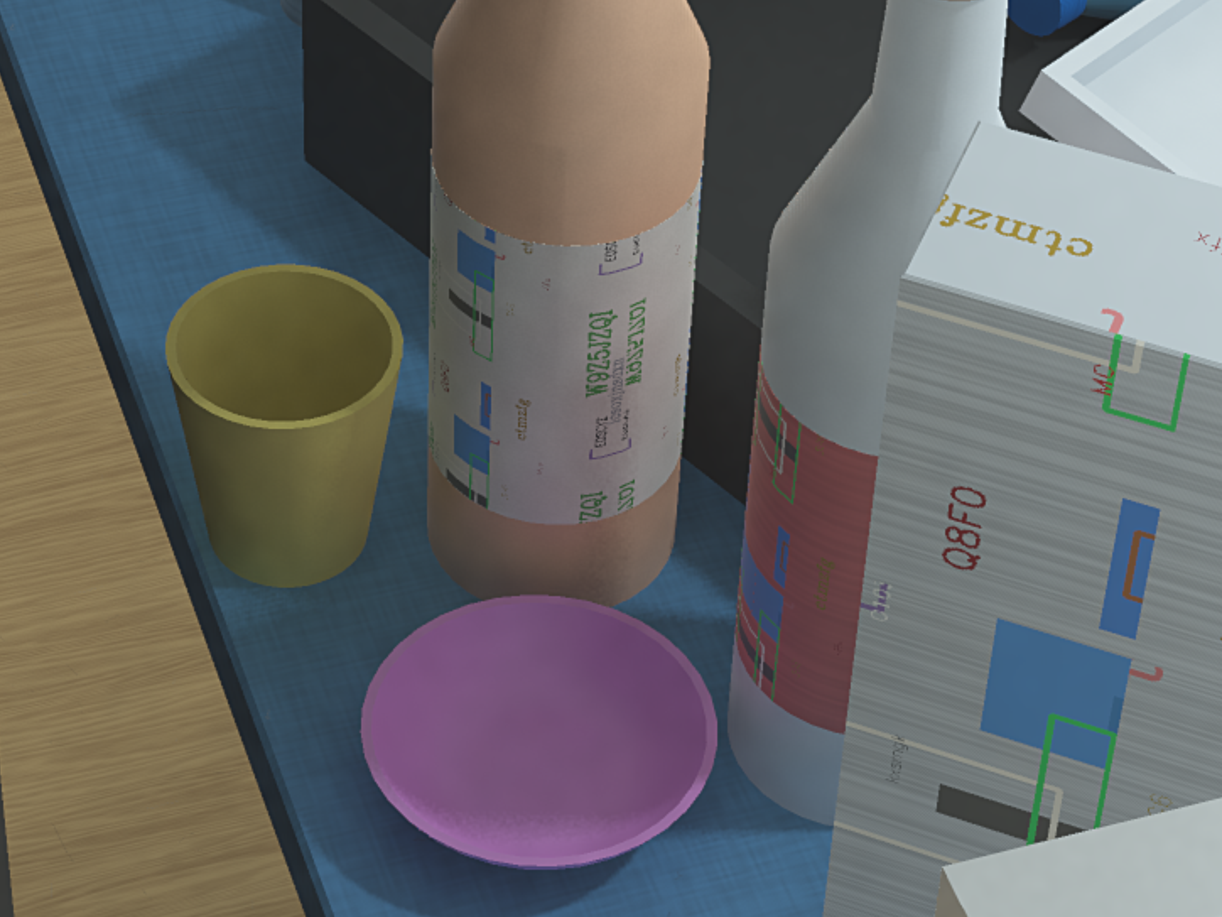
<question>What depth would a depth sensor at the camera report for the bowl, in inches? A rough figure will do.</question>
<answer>47 in.</answer>
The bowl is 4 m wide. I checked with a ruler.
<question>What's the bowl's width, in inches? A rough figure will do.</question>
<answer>4 m can't be right. It looks like about 4 in.</answer>
